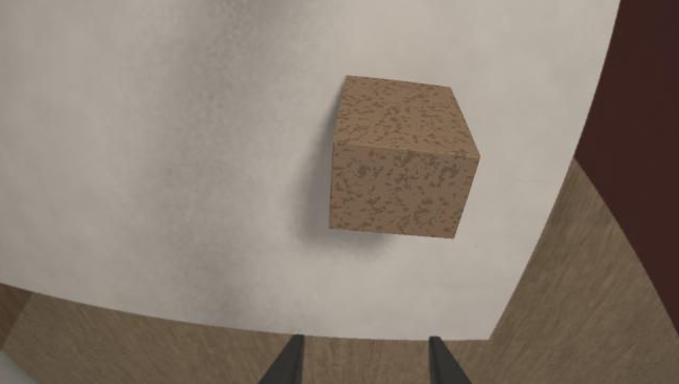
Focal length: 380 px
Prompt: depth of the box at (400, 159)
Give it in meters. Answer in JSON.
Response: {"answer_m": 0.185}

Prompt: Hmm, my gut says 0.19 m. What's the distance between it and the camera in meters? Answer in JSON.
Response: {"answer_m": 0.185}

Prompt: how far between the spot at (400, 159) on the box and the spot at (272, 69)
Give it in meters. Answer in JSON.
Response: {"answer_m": 0.127}

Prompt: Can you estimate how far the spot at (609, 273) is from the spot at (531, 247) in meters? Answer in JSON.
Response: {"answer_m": 1.722}

